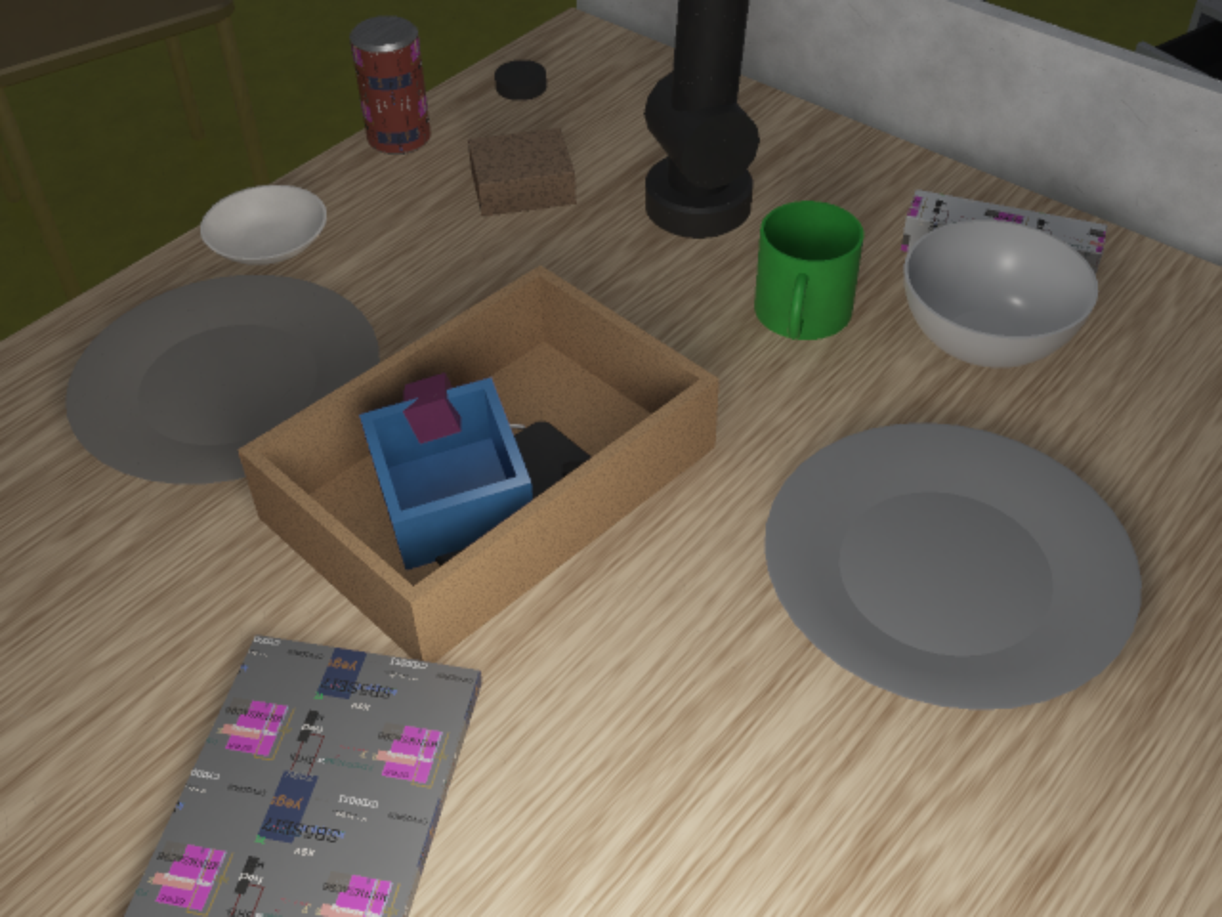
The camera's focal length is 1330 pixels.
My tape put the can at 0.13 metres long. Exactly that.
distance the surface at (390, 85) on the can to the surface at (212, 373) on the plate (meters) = 0.35
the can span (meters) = 0.13
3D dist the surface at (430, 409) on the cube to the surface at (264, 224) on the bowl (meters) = 0.396
